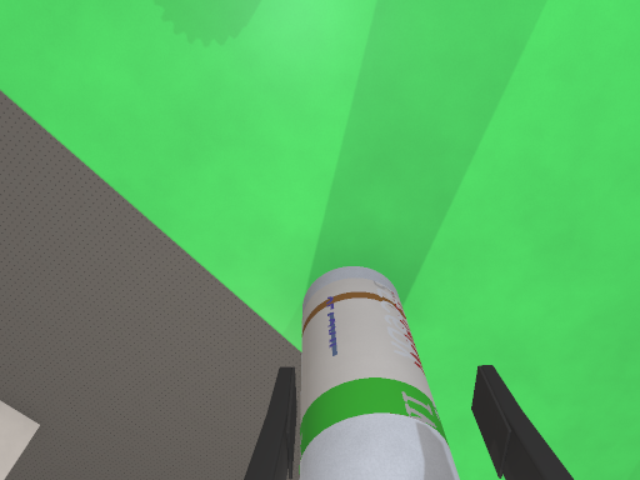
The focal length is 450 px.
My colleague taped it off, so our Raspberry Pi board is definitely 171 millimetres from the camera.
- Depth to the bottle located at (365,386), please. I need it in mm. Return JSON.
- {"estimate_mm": 196}
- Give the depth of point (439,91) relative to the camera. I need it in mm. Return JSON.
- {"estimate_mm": 247}
